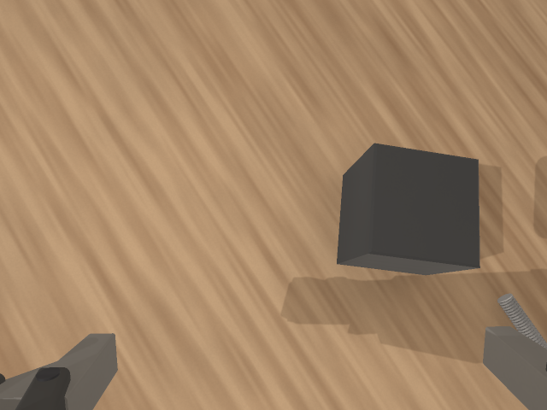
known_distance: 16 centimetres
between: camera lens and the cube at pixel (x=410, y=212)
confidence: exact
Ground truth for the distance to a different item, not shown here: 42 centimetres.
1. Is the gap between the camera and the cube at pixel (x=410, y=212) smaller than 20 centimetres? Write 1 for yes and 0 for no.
1
